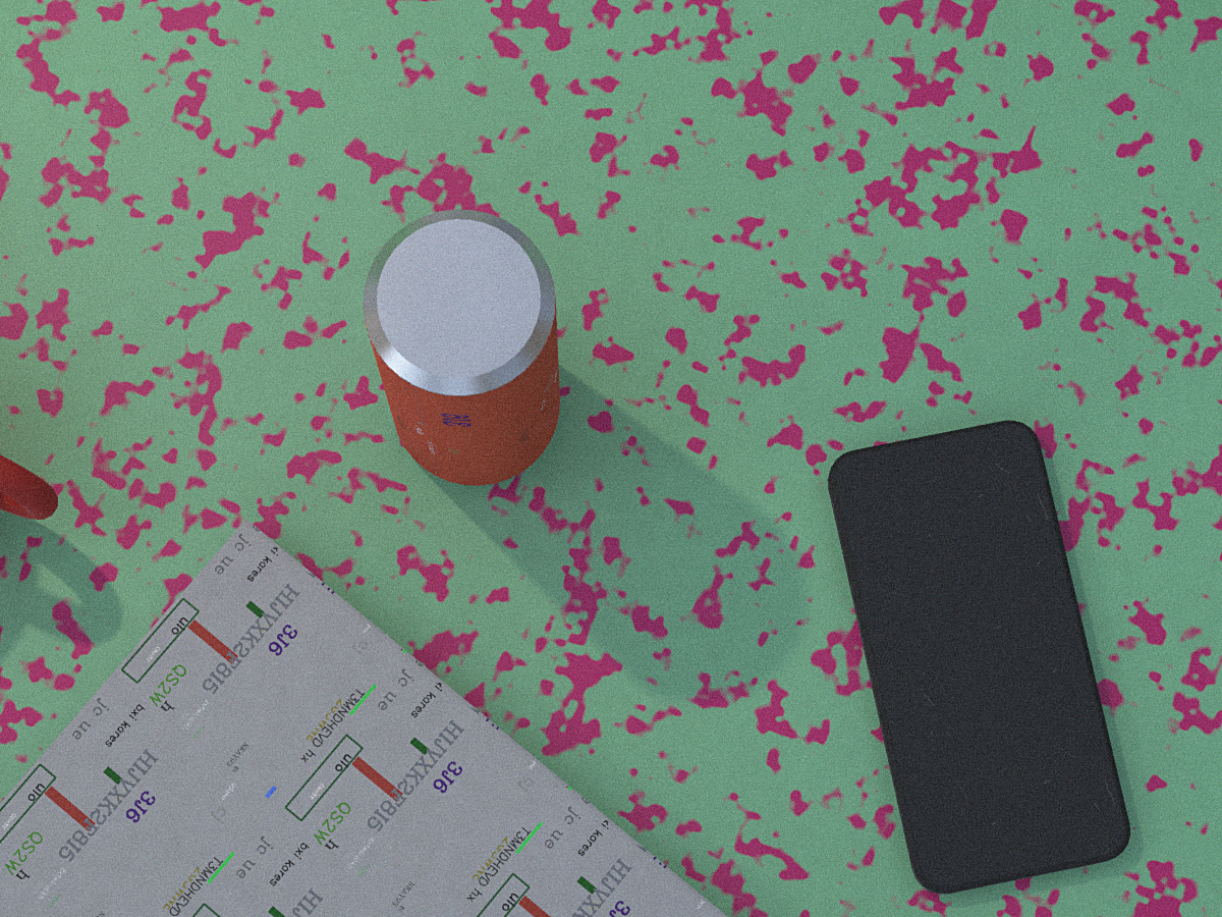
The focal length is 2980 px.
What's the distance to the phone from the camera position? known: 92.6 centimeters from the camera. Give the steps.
Distance from the camera = 92.6 cm (from the question)
No estimate is needed, so the answer is 92.6 cm.
